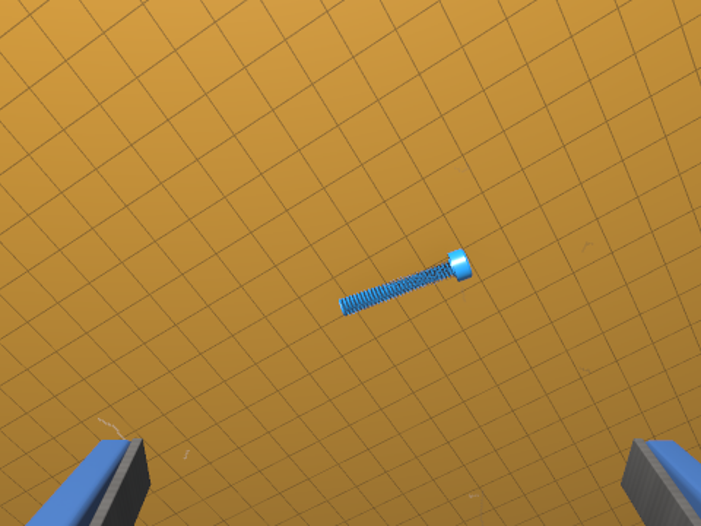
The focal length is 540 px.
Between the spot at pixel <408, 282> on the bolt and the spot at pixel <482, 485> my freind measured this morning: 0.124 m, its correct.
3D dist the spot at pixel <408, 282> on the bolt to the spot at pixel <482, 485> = 0.124 m
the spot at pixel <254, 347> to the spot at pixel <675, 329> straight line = 0.182 m
